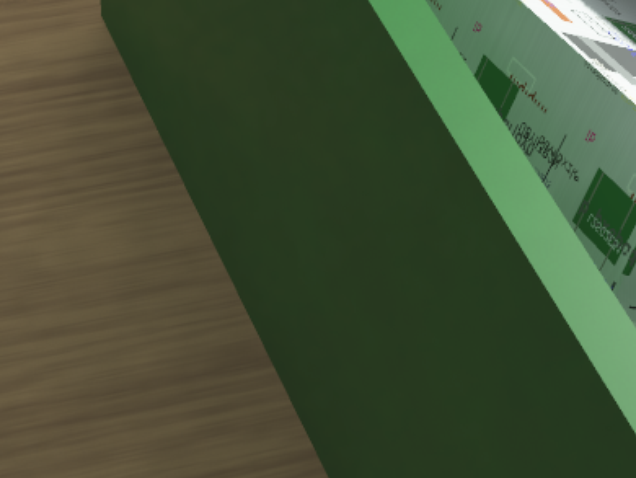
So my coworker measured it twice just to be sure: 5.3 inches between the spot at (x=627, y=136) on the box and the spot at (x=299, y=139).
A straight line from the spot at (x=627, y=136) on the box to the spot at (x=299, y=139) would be 5.3 inches long.
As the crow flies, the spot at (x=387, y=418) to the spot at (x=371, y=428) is 0.9 inches.
